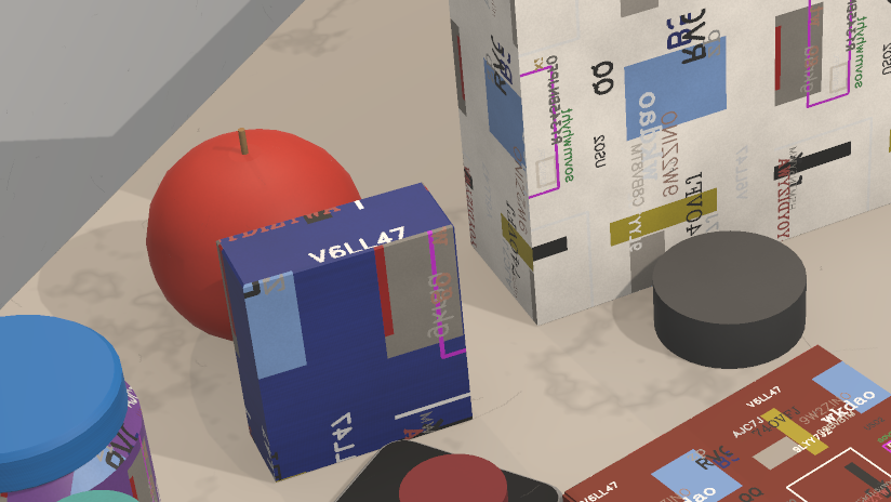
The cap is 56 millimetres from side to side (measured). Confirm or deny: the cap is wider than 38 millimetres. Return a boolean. True
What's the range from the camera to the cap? Approximately 879 millimetres
